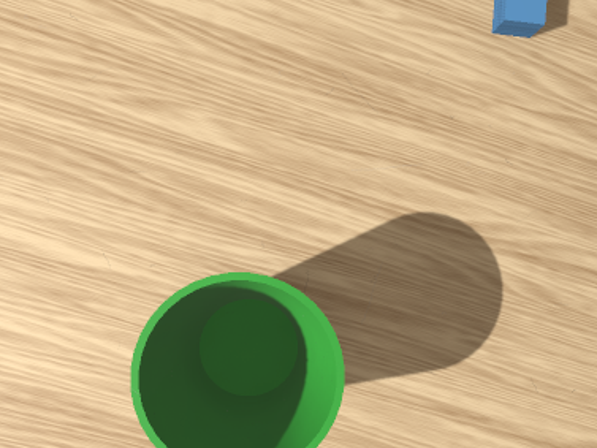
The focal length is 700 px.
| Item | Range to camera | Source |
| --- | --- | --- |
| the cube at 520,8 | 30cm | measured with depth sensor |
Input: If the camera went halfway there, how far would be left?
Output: It works out to 15cm.
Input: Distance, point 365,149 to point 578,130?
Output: I get 10cm.
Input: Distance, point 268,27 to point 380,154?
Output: It comes to 7.3cm.
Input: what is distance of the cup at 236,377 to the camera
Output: 30.2cm.
